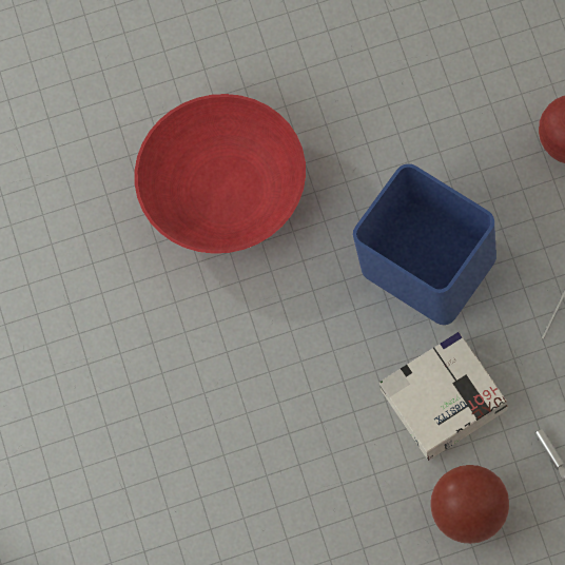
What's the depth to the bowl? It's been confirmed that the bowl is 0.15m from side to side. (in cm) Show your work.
Real size ~ 15.0 cm (from the question)
Edge pixels: (135, 173), (305, 173)
Size in the image = 305 - 135 = 170 px
Focal length ~ 2080 px
Depth = focal length * real size / size in the image = 2080 * 15.0 / 170 = 183.5 cm
